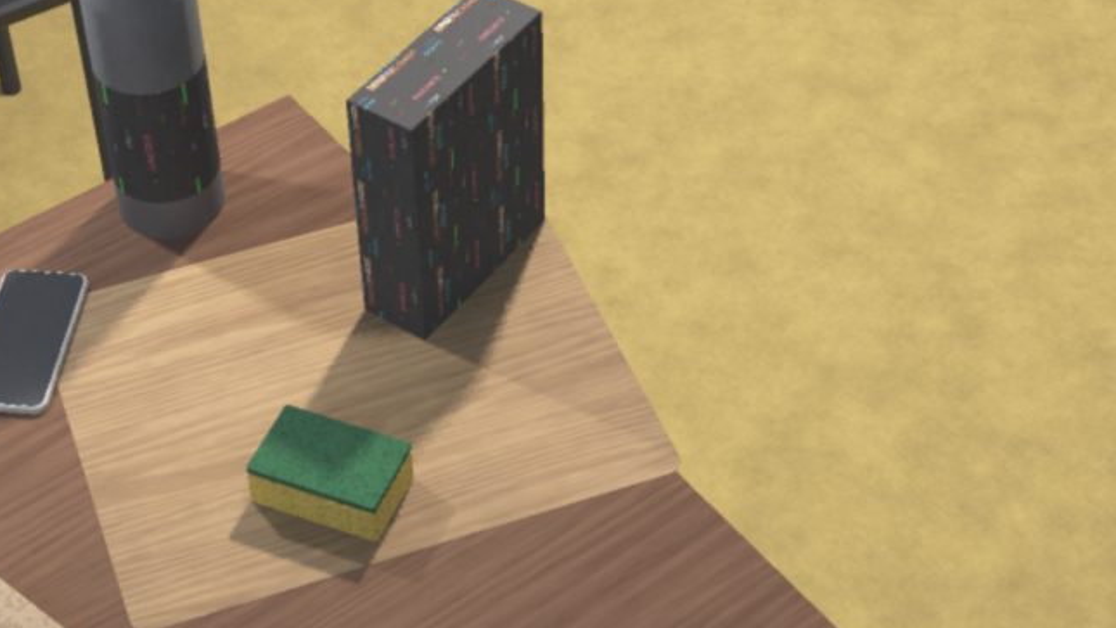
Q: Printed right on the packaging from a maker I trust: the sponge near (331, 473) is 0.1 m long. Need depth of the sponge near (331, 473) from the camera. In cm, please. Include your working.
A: Real span = 10.0 cm (from the question)
Edge pixels: (259, 448), (402, 495)
Span in the image = sqrt((402 - 259)^2 + (495 - 448)^2) = 151 px
Focal length ≈ 2340 px
Distance from the camera = focal length * real span / span in the image = 2340 * 10.0 / 151 = 155.0 cm
